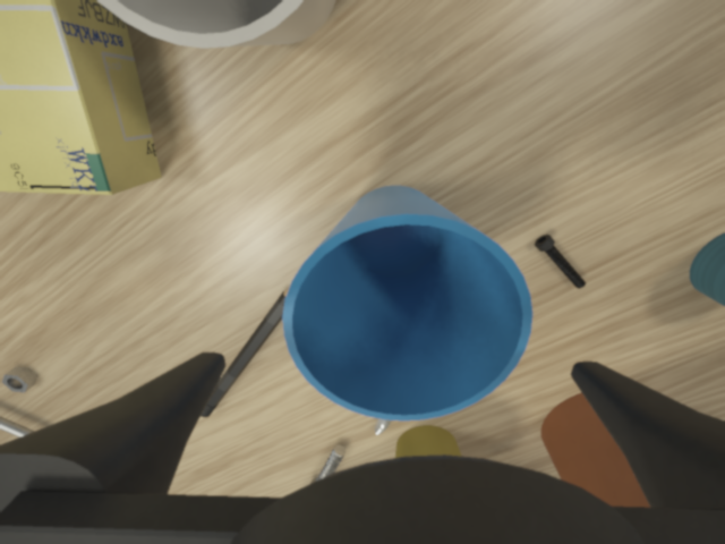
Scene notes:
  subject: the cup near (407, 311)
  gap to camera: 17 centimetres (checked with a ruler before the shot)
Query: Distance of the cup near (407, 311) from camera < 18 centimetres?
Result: Yes
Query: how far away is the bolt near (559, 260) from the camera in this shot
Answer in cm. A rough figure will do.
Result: 18
